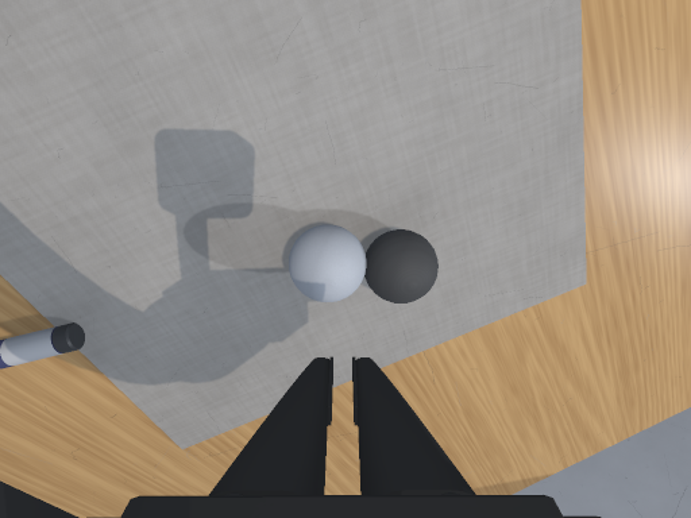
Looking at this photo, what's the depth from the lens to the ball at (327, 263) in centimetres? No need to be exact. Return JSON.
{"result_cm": 19}
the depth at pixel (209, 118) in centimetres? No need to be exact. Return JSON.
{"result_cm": 18}
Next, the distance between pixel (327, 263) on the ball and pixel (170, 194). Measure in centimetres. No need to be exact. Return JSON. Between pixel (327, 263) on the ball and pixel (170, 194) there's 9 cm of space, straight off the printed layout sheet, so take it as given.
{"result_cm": 9}
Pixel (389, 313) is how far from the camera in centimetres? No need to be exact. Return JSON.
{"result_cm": 26}
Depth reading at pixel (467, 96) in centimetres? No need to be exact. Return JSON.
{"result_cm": 20}
